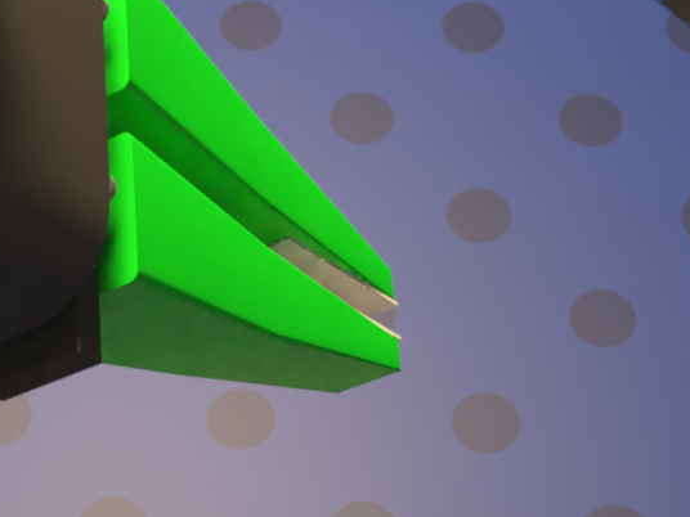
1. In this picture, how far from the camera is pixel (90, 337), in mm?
Approximately 377 mm
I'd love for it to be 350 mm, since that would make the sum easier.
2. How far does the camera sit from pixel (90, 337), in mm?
Approximately 377 mm
